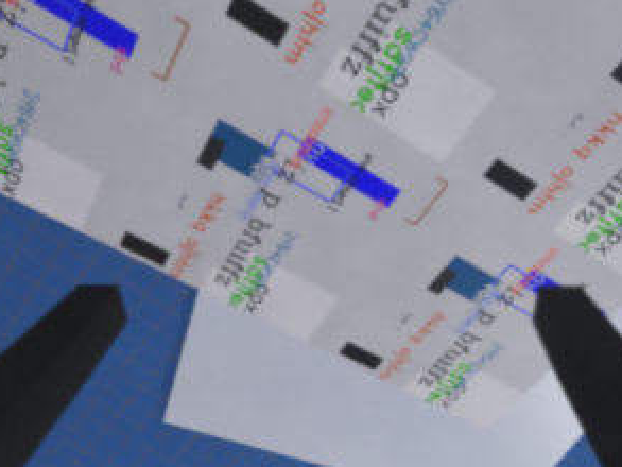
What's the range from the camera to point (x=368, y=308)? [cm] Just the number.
24.5
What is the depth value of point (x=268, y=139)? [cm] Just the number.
20.8
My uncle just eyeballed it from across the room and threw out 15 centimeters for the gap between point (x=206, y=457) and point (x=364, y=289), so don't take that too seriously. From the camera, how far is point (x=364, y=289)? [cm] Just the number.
24
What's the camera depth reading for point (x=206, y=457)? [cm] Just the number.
32.1
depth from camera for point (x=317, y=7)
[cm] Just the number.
17.9
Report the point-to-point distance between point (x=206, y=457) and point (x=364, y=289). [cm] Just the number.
16.2
